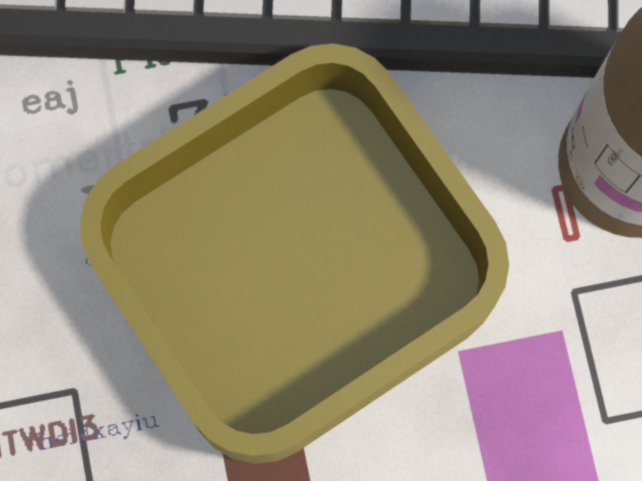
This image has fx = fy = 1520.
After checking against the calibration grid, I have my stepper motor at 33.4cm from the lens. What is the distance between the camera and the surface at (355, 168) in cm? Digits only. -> 42.2
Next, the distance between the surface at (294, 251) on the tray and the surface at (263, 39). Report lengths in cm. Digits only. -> 5.9
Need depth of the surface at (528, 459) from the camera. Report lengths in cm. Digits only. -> 40.8
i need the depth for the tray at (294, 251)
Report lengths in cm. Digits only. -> 41.6
